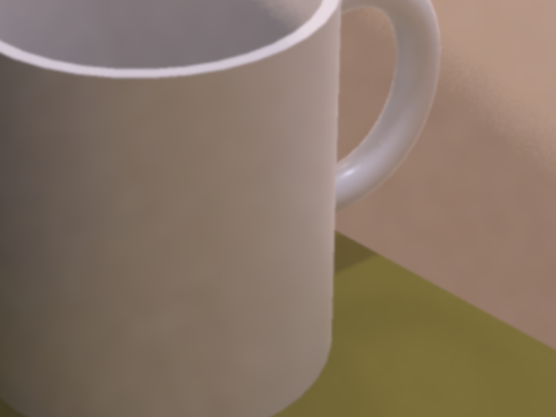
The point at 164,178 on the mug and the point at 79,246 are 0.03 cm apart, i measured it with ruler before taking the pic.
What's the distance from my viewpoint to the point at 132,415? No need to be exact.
41 cm.

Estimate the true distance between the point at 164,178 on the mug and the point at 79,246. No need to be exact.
0.03 cm can't be right. It looks like about 2 cm.

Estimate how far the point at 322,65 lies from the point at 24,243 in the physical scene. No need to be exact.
7 cm.

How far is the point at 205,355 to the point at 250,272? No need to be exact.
2 cm.

